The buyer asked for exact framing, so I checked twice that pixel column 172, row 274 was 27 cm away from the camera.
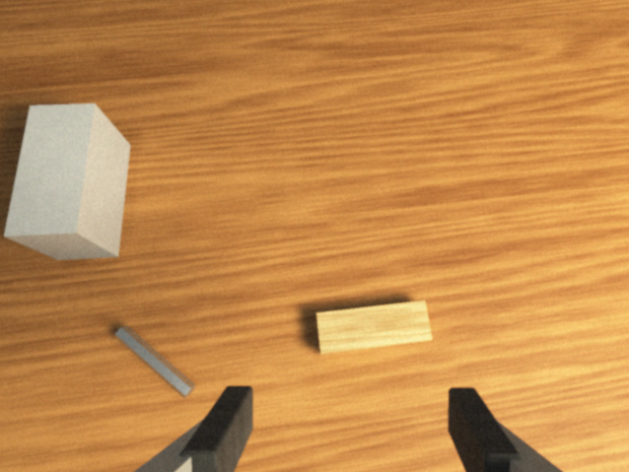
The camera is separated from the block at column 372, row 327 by 24.2 cm.
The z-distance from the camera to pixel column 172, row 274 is 27 cm.
